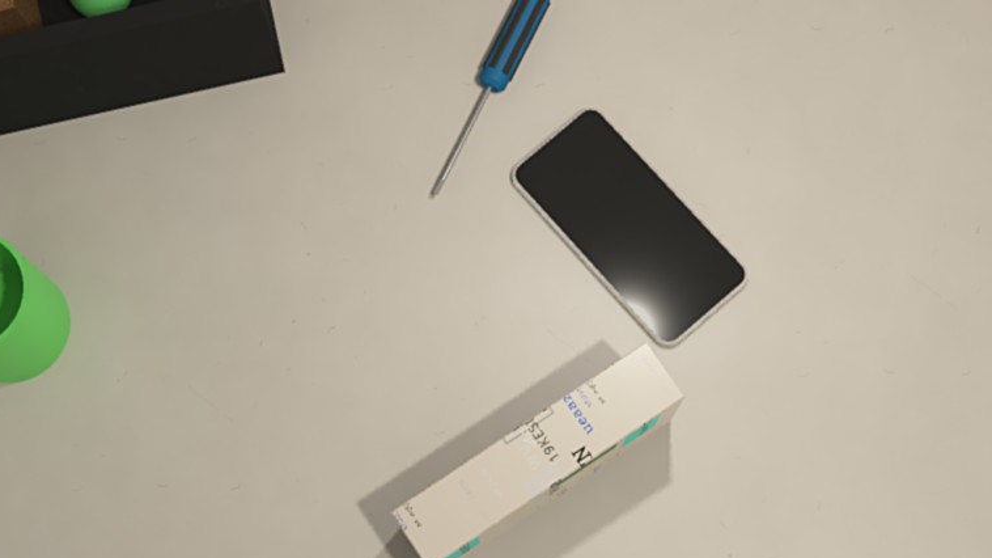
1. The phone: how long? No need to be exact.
15cm
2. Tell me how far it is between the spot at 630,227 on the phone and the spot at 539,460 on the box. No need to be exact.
19cm
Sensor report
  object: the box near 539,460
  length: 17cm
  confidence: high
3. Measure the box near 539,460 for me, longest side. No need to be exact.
17cm
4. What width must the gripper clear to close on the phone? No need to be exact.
7cm
